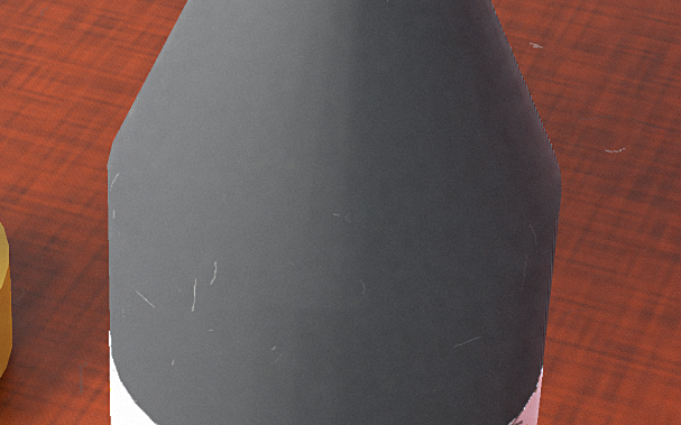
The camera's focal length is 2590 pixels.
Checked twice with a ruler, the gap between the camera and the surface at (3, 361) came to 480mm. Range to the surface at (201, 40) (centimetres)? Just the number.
29.1

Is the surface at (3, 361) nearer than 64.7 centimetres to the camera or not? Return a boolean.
True

